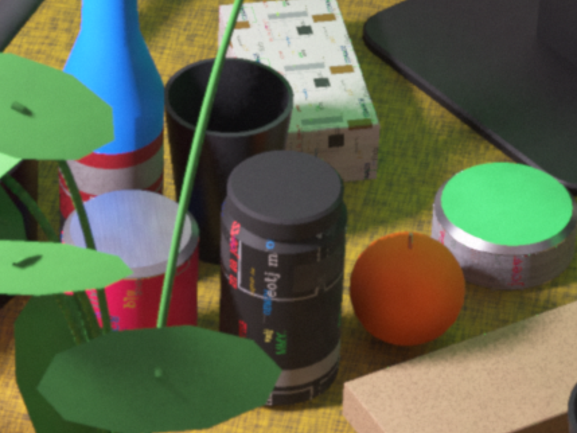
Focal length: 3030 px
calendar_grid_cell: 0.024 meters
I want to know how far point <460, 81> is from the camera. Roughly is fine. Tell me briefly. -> 1.9 meters from the camera.
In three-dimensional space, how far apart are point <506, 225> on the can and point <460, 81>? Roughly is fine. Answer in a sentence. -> That's roughly 0.2 meters.
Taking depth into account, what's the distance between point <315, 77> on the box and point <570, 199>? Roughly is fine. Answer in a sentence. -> I'd say 0.2 meters.
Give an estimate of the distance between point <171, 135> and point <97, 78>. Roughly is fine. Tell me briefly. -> Looks like 0.1 meters.
